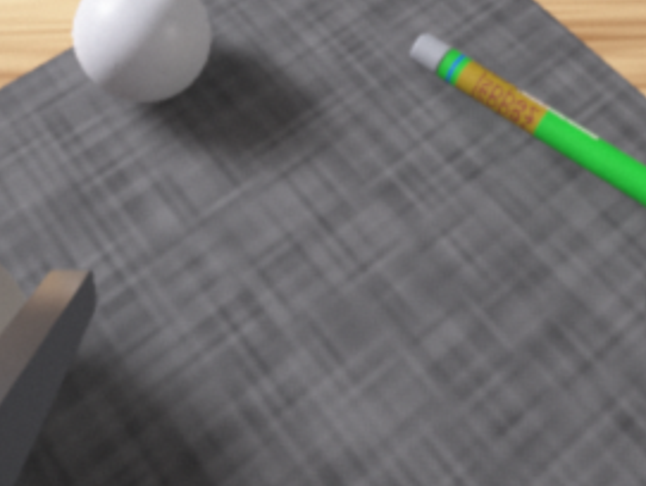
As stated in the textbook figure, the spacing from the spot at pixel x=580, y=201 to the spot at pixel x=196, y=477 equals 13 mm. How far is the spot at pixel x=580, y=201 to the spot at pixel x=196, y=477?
13 mm can't be right. It looks like about 12.8 centimeters.
